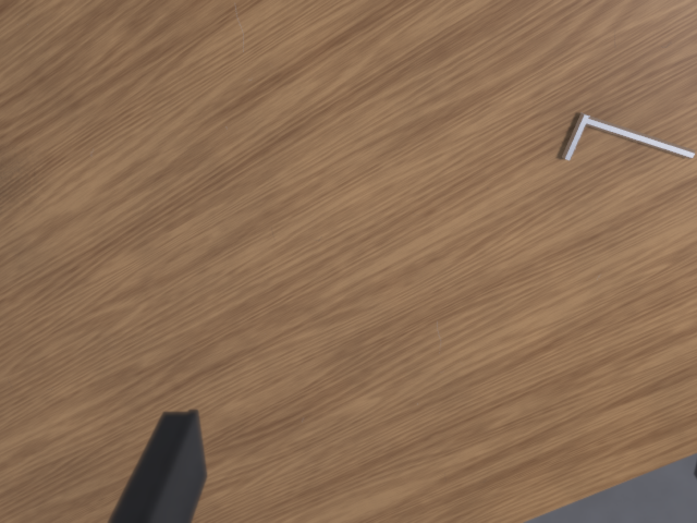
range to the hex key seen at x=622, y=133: 11.9in
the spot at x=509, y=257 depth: 13.3in
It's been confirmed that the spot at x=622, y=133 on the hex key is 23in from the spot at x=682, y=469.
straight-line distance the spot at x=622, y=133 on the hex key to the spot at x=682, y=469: 23in
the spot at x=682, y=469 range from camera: 28.4in
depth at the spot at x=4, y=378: 15.2in
